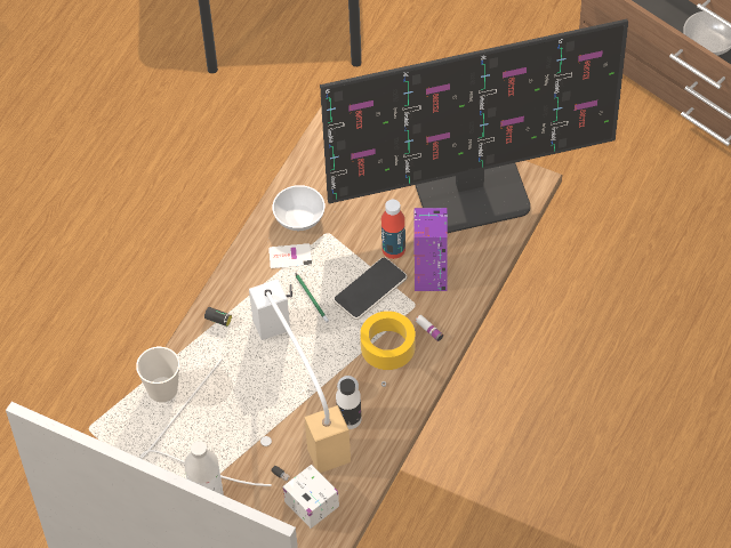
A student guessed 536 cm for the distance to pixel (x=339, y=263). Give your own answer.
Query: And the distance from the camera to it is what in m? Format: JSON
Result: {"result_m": 4.62}
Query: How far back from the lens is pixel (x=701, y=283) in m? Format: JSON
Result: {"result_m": 5.47}
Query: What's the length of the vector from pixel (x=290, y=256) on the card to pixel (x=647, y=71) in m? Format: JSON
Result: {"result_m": 1.5}
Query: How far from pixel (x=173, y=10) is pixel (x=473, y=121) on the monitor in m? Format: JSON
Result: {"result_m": 1.73}
